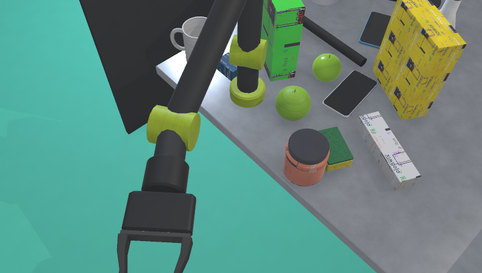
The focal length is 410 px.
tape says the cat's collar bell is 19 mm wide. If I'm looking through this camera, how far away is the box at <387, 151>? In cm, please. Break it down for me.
Actual size: about 5.9 cm
Edges: (374, 158), (399, 143)
Size in the image = sqrt((399 - 374)^2 + (158 - 143)^2) = 29 px
Depth = focal length * actual size / size in the image = 410 * 5.9 / 29 = 83.4 cm
